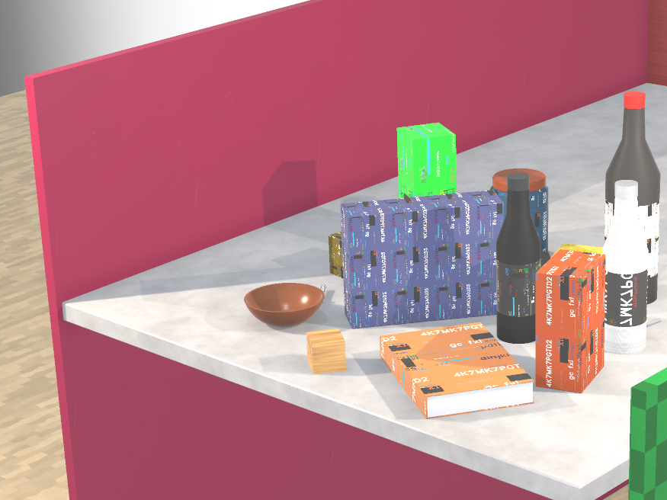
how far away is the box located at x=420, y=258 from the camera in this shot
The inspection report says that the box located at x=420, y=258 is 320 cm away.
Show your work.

Depth: about 320.0 cm (as stated)
So the depth is 320.0 cm.
